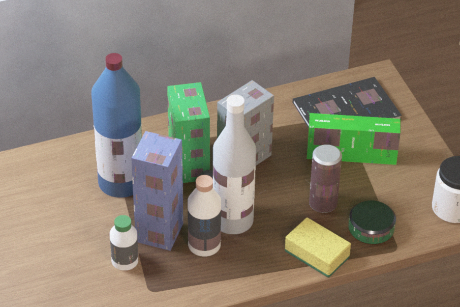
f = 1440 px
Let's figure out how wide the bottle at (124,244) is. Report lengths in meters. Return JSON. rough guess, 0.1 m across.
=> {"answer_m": 0.05}
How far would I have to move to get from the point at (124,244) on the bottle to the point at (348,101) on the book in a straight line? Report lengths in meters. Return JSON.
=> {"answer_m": 0.62}
